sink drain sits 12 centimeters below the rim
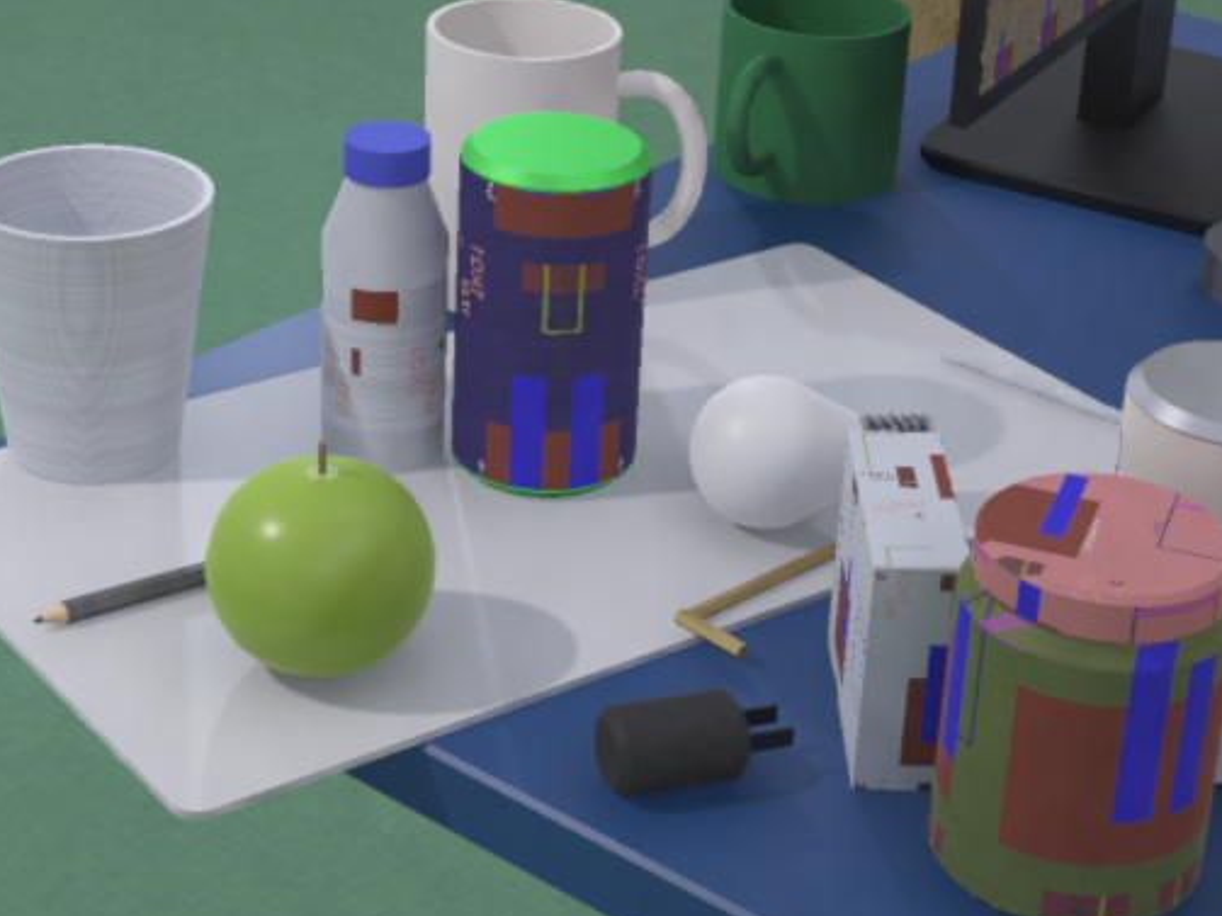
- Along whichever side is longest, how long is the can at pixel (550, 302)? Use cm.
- around 13.3 centimeters
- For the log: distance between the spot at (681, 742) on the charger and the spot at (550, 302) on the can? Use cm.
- around 18.6 centimeters
